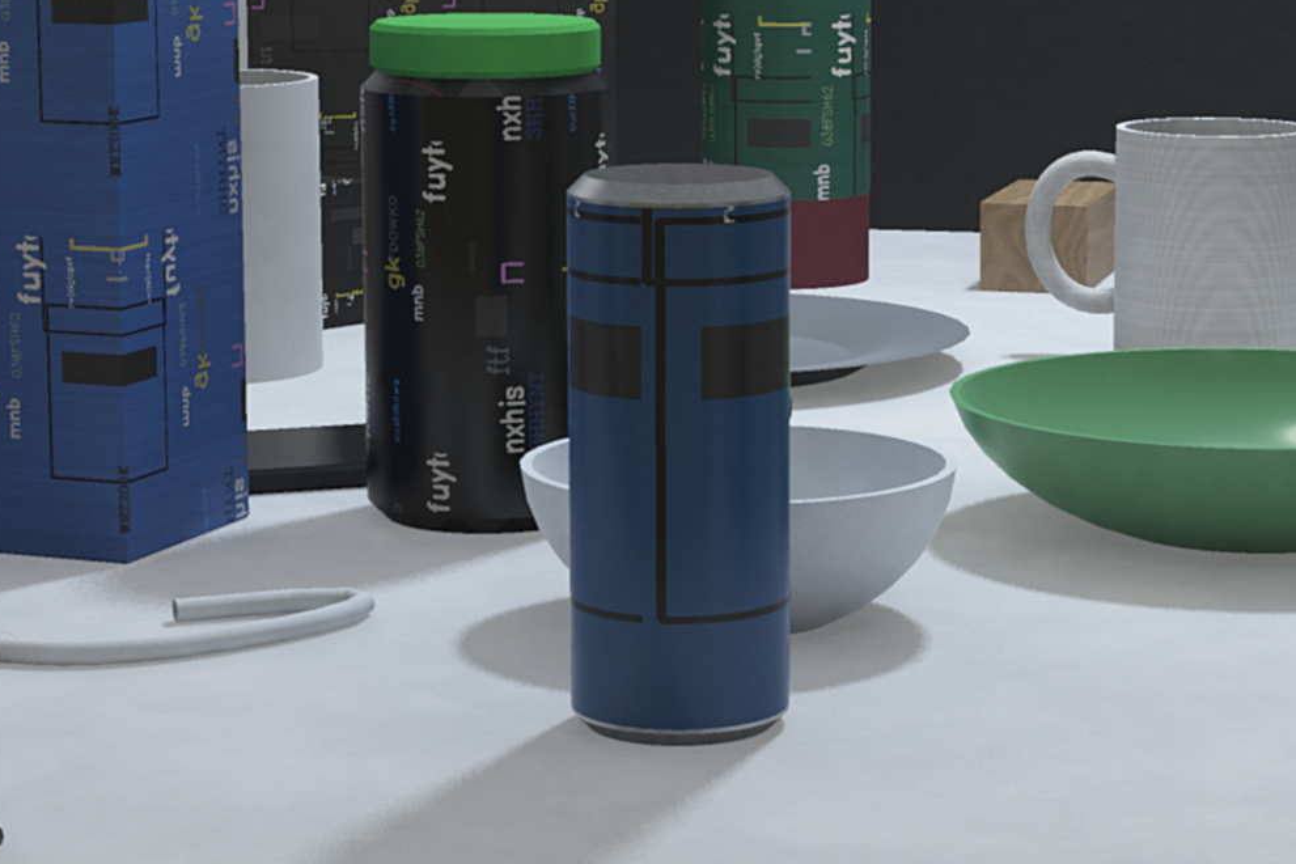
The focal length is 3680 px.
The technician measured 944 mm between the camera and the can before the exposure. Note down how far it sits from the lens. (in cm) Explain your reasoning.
Distance: about 94.4 cm (given)
There's nothing to calculate: the depth is 94.4 cm.
